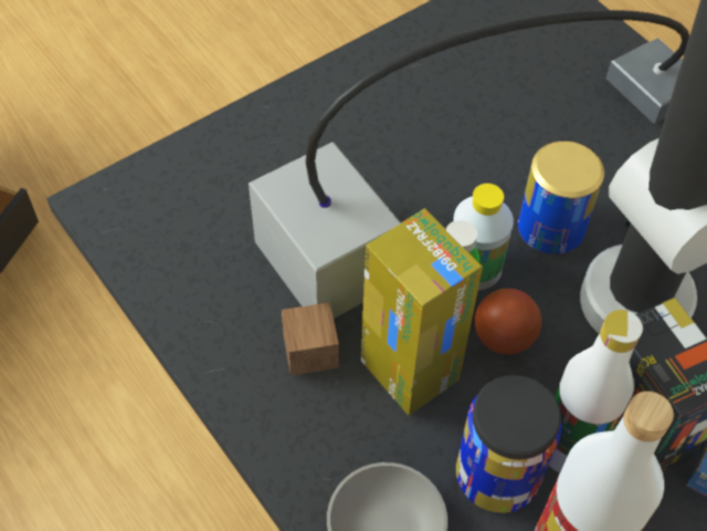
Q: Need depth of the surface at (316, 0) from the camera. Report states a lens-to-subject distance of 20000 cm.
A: That 20000 cm doesn't fit this picture. I'd estimate 248 cm.
